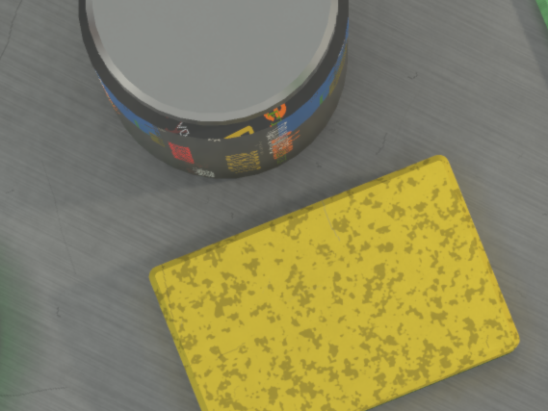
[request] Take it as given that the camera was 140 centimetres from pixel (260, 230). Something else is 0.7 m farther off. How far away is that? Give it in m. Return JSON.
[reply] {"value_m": 2.1}
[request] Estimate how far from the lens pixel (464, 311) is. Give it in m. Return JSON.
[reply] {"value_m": 1.396}
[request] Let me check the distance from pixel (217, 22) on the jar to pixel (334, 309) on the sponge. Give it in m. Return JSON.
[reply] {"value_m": 0.158}
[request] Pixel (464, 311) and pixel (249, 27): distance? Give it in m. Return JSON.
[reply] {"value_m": 0.17}
